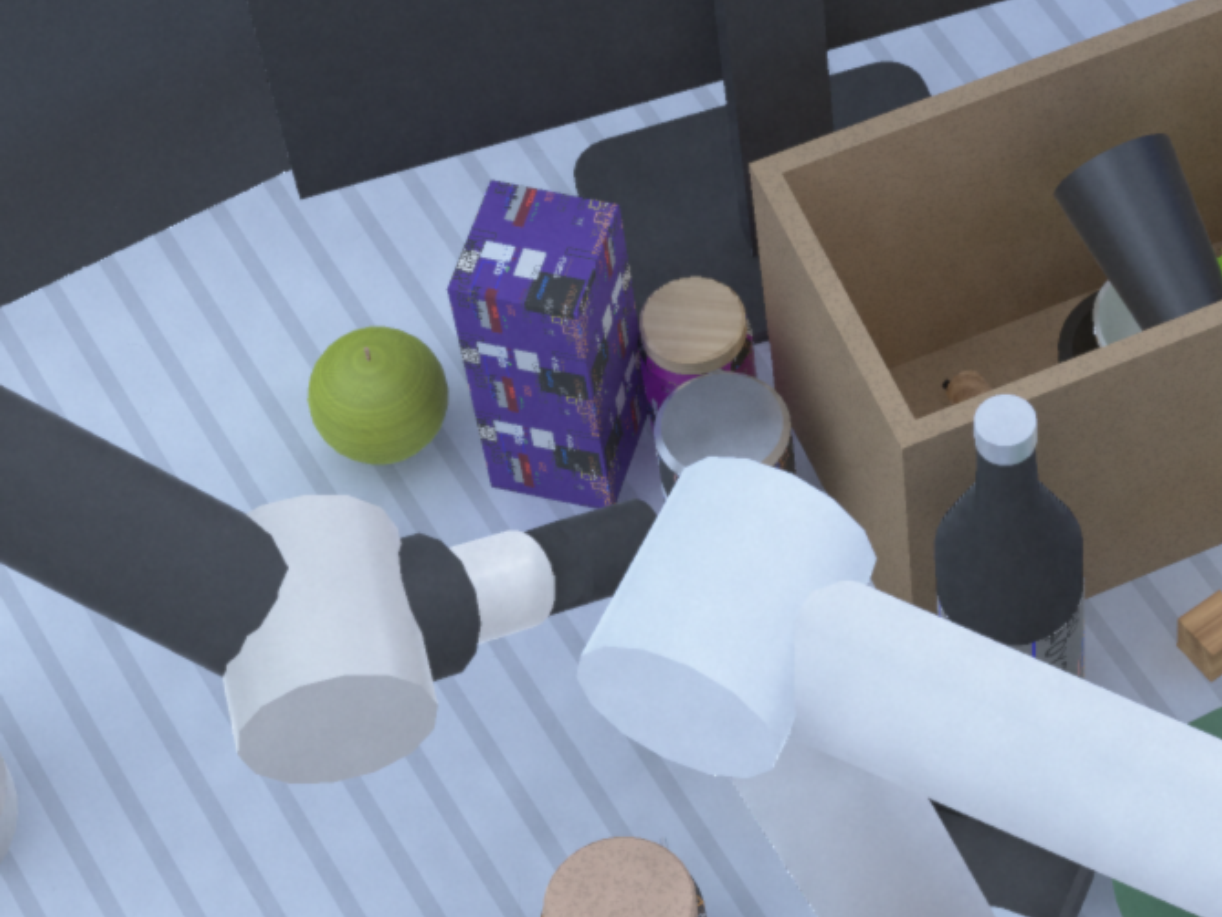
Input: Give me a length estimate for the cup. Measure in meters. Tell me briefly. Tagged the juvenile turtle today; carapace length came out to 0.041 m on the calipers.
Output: The span of the cup along its longest direction is 0.1 m.
